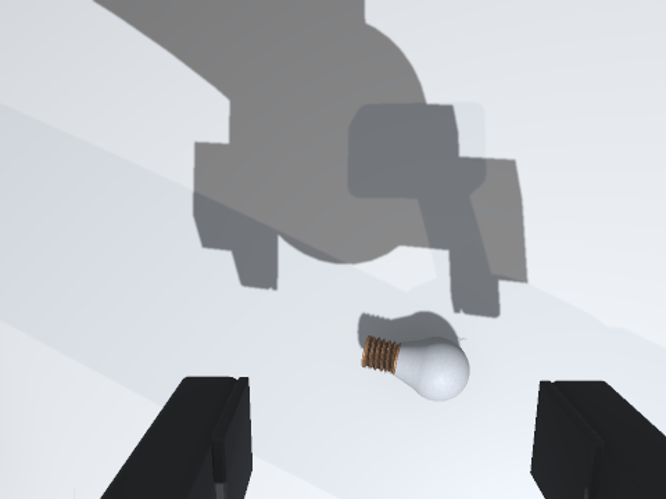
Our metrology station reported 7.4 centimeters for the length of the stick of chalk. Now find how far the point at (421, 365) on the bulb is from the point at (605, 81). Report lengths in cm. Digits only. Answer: 12.6
